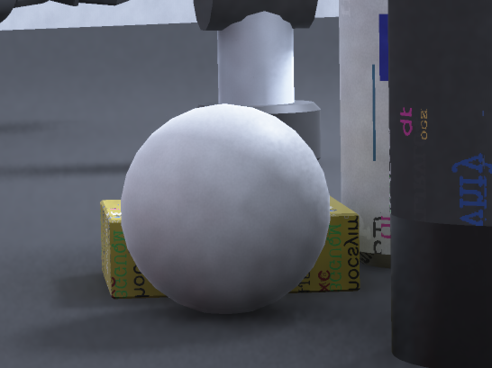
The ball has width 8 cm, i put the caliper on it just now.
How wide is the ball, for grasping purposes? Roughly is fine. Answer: 8 cm
